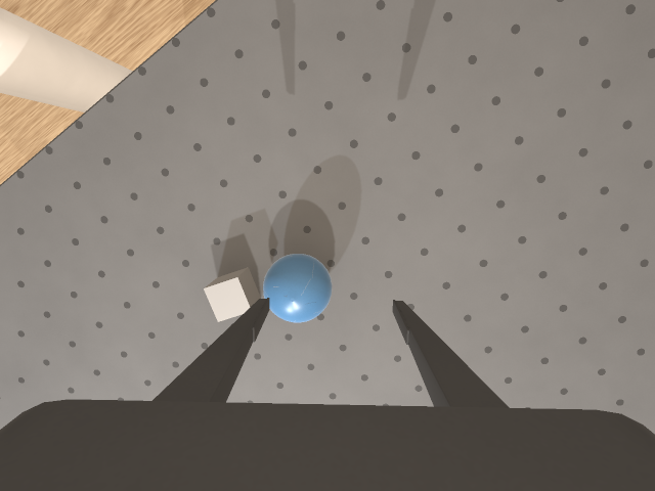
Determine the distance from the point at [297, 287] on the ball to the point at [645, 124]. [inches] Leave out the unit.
8.9
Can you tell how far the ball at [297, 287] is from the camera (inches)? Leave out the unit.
7.7
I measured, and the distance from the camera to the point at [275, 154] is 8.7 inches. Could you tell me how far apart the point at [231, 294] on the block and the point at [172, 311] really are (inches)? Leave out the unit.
2.4
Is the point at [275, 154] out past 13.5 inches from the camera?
no
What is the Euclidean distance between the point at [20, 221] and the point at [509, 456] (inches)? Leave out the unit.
12.3
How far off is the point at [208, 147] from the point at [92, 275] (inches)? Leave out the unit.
4.9
